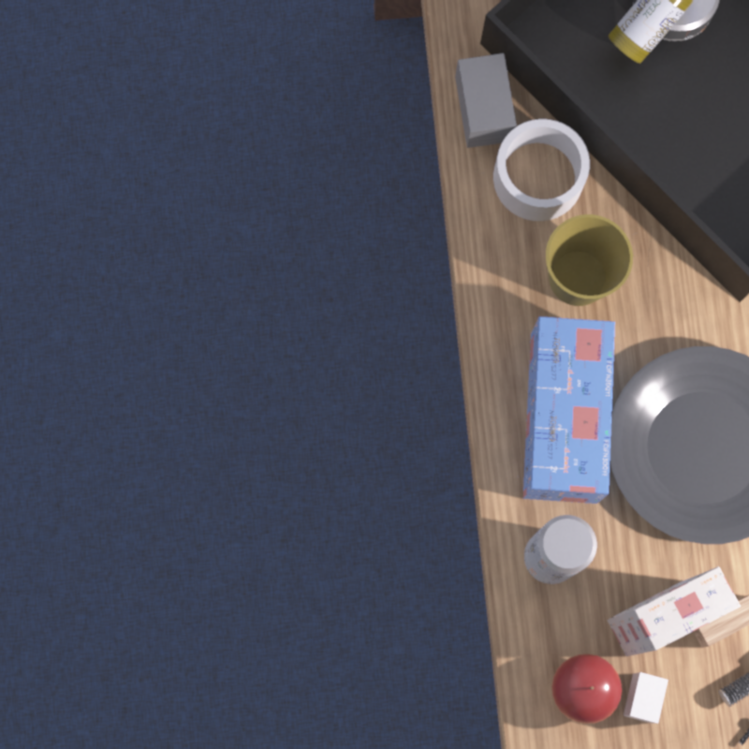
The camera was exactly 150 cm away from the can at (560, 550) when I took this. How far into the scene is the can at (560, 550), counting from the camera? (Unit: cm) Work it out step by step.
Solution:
Distance from the camera = 150.0 cm, as given
No estimate is needed, so the answer is 150.0 cm.
